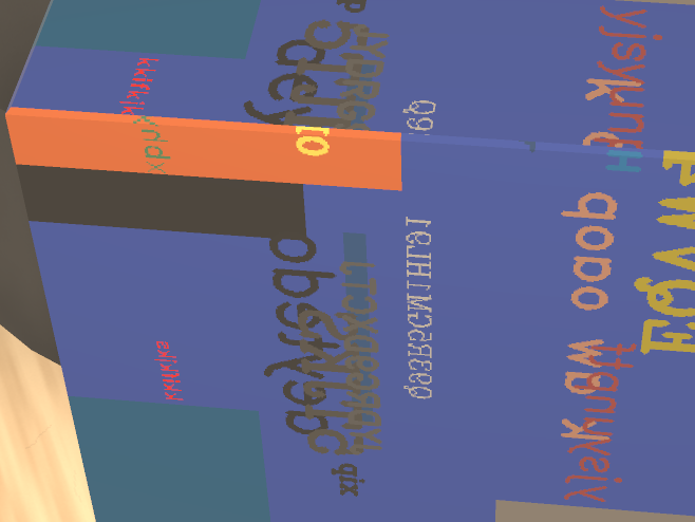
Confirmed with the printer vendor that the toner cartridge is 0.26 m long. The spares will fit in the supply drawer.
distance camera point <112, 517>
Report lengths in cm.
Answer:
33.6 centimetres
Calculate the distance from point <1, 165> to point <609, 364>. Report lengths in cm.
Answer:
22 centimetres
